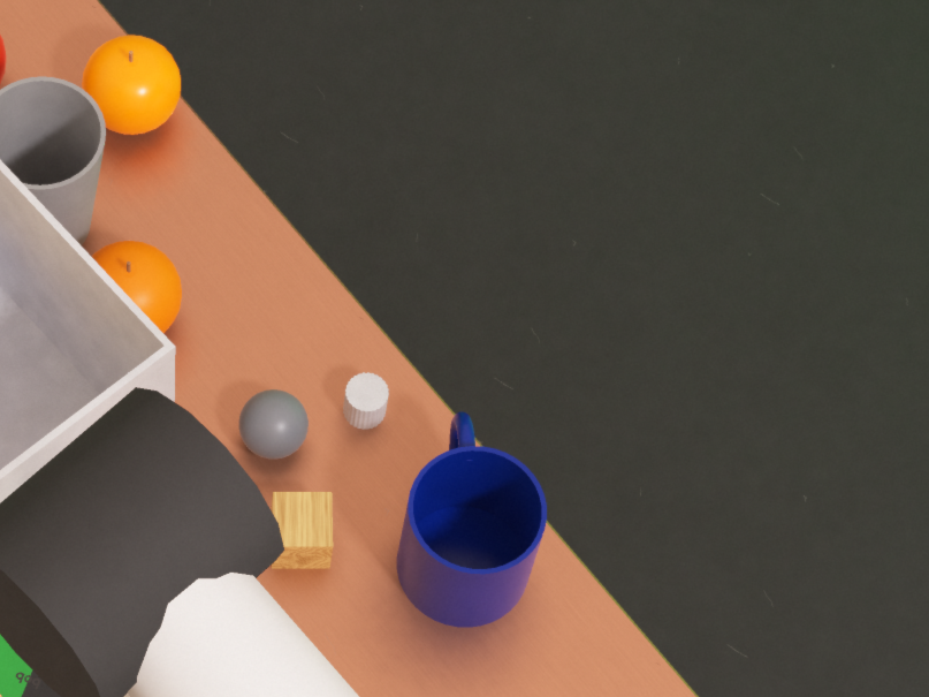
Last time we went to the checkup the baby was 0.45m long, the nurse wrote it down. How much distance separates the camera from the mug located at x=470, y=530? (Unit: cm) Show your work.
Real span ≈ 8.2 cm
Opposite edges: (408, 503), (538, 546)
Apparent span = √((538 - 408)² + (546 - 503)²) = 137 px
Focal length ≈ 2880 px
Distance = focal length × real span / apparent span = 2880 × 8.2 / 137 = 172.4 cm
